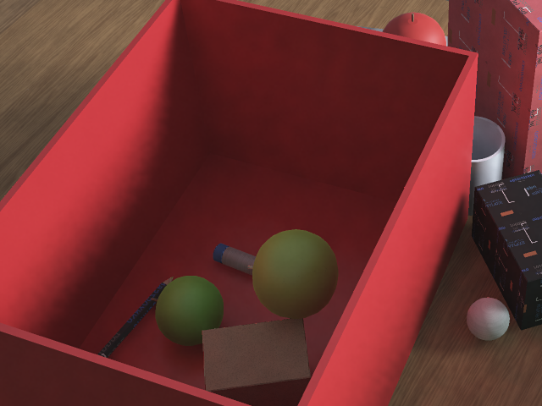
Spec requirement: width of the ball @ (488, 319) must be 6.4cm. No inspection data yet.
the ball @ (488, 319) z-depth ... 97.4cm
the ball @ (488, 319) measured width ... 3.8cm
